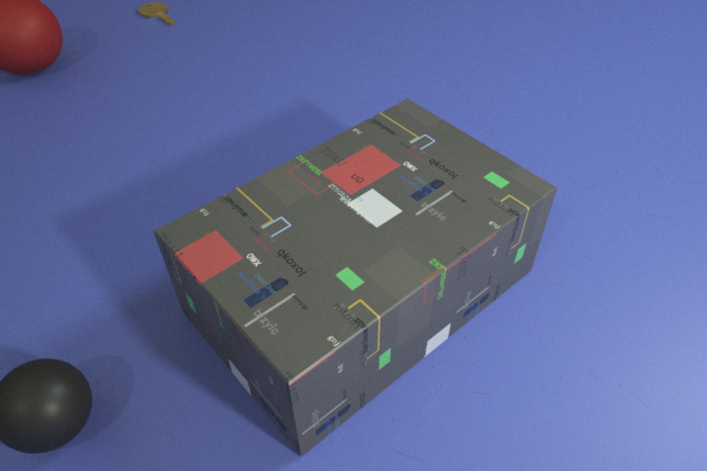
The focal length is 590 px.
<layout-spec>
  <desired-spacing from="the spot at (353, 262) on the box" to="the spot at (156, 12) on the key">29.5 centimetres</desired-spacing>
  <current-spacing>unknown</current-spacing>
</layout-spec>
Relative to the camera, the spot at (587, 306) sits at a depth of 31.6 centimetres.
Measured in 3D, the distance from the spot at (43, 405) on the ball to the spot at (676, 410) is 27.8 centimetres.
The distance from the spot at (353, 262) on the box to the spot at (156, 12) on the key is 41.1 centimetres.
